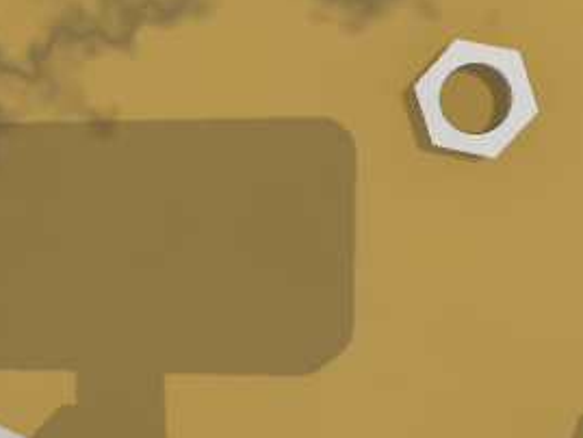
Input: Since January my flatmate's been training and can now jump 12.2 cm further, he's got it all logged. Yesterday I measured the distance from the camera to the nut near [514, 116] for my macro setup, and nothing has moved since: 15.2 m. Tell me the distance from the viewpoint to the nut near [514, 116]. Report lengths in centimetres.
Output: 15.2 m can't be right. It looks like about 15.2 cm.
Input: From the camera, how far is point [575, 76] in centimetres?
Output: 15.9 cm.
